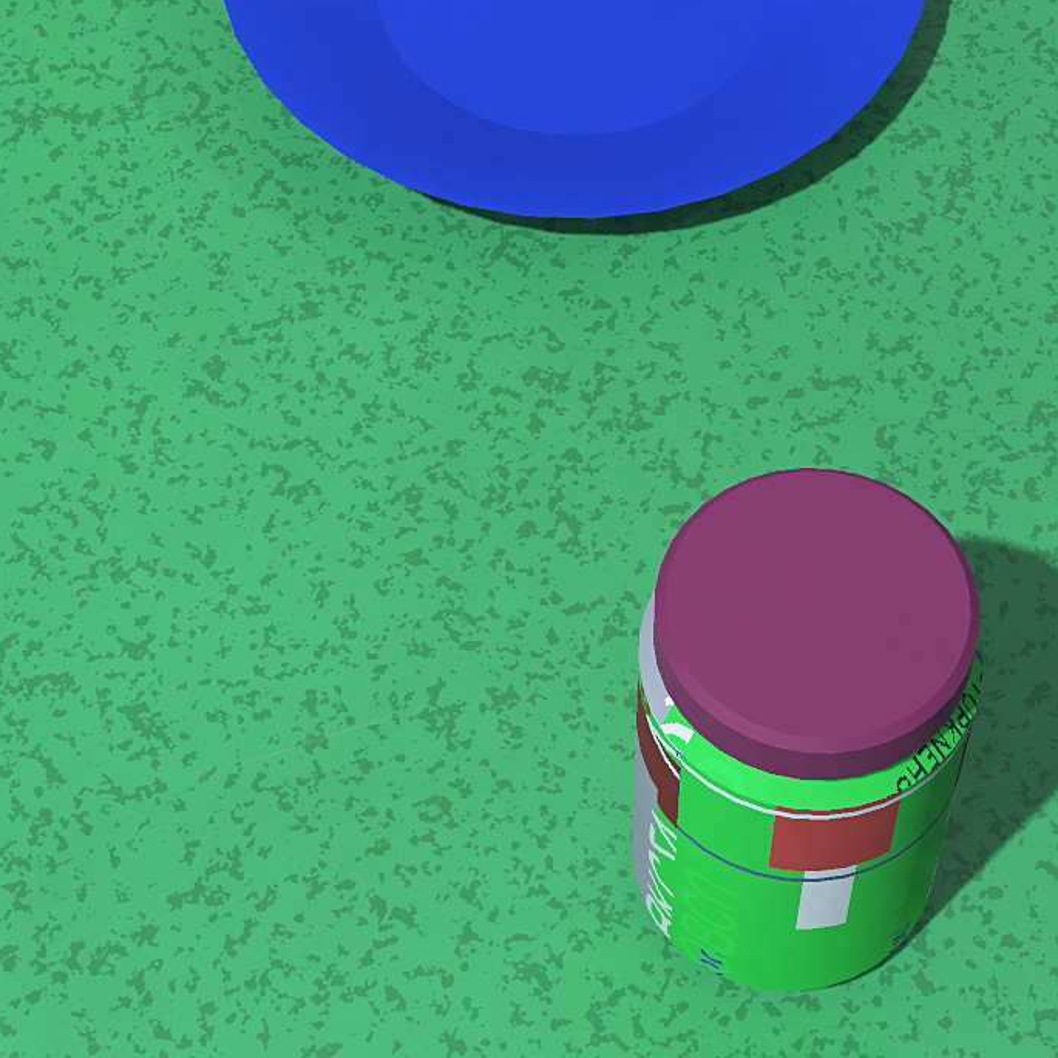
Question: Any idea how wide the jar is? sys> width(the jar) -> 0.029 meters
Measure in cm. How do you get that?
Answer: Physical size ≈ 2.9 cm (your figure)
Answer: 2.9 cm
